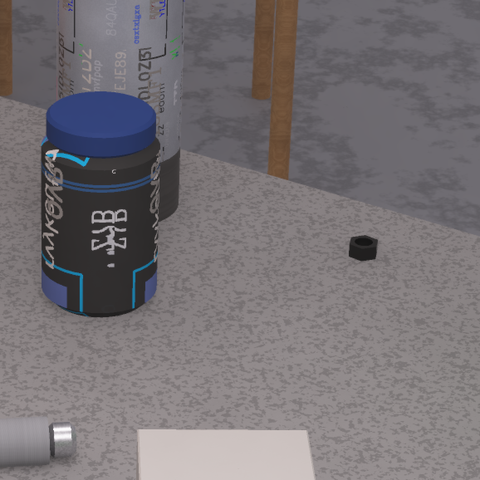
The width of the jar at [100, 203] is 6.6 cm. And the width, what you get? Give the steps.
Real size = 6.6 cm (from the question)
No estimate is needed, so the answer is 6.6 cm.
